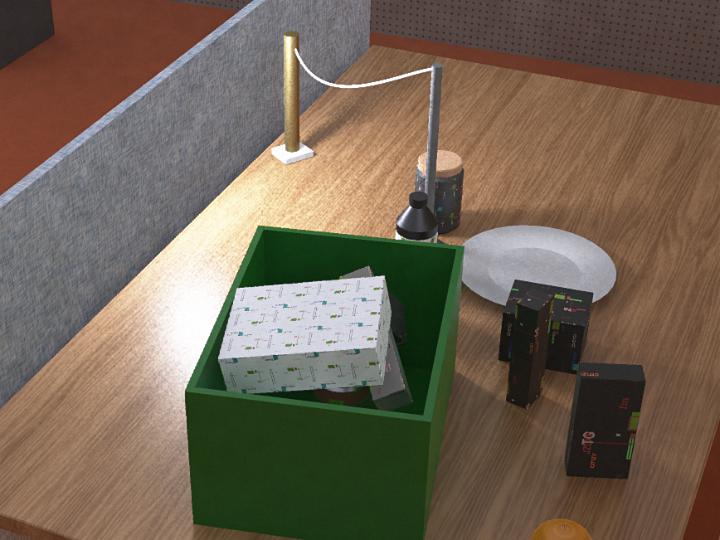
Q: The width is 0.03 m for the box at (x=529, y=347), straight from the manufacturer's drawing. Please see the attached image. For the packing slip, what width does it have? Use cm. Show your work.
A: Physical span: about 3.0 cm (given)
There's nothing to calculate: the width is 3.0 cm.
